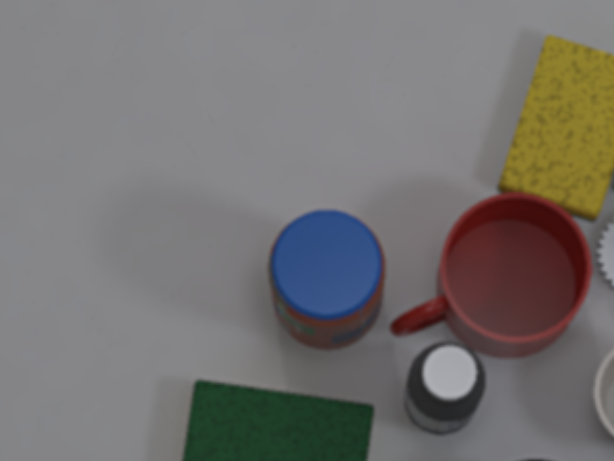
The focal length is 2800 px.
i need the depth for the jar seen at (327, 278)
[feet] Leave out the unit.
5.3
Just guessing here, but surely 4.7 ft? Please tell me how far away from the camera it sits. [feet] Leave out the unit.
5.3
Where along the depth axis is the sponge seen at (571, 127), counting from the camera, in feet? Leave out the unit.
5.7
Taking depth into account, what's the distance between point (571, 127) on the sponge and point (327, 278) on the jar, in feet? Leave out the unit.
0.7
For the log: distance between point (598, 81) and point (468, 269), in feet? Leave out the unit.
0.5
